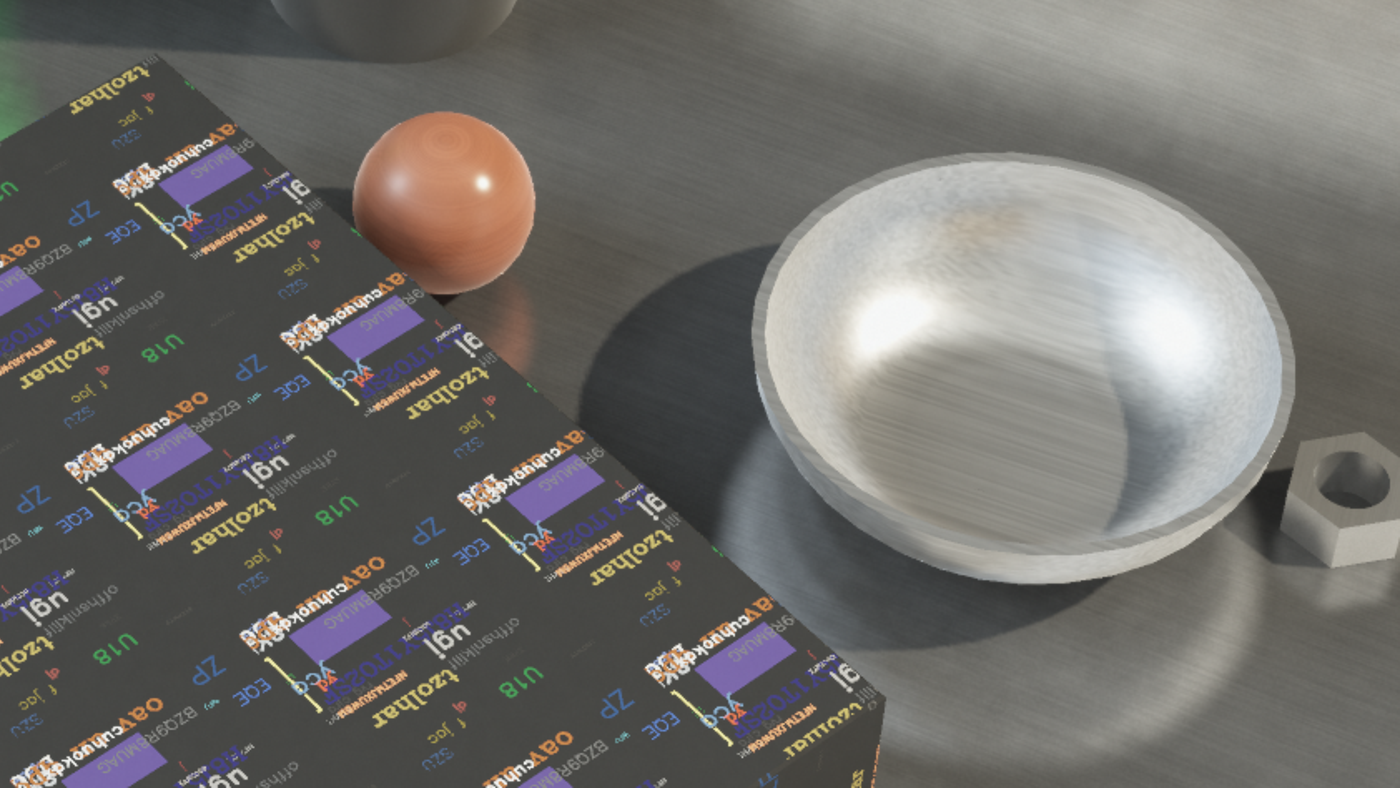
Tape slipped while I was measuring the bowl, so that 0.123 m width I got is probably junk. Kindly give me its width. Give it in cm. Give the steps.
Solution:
Depth ≈ 114.3 cm
Opposite edges: (755, 368), (1294, 368)
Apparent size = 1294 - 755 = 539 px
Focal length ≈ 5230 px
Real size = depth × apparent size / focal length = 114.3 × 539 / 5230 = 11.8 cm
